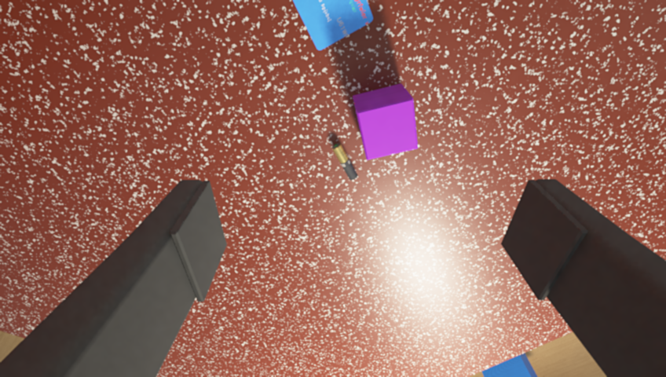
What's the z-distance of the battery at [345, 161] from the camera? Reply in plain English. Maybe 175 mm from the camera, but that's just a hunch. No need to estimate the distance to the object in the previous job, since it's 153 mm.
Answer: Relative to the camera, the battery at [345, 161] sits at a depth of 319 mm.
